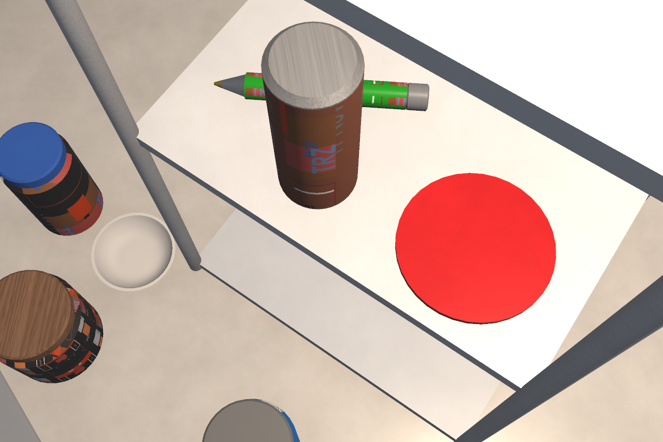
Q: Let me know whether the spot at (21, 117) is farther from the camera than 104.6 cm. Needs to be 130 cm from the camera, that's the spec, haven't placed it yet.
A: nope
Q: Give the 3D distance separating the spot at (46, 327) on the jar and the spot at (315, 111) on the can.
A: ~38.9 cm
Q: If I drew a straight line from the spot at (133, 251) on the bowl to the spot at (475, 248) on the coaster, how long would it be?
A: ~41.7 cm
